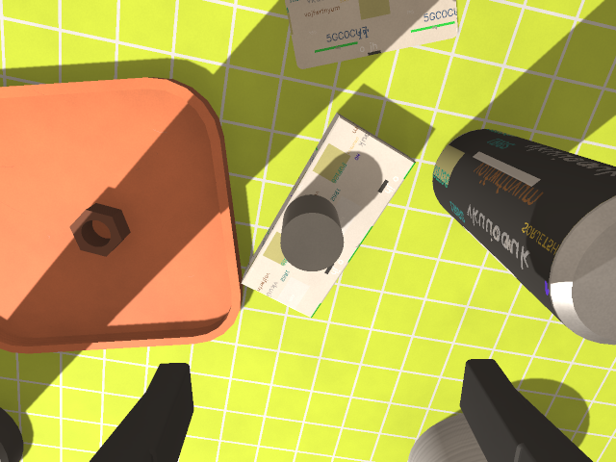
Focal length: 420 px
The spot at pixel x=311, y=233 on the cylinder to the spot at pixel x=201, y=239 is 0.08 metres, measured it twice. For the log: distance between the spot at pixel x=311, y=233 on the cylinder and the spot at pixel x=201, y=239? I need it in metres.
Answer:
According to the information above, 0.08 m.
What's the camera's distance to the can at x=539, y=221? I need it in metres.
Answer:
0.13 m.
